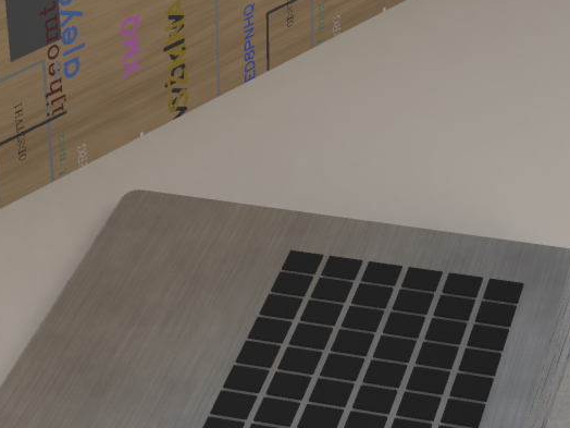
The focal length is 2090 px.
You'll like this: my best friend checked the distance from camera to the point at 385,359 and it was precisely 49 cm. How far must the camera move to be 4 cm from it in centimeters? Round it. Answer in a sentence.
That would be 45 cm.

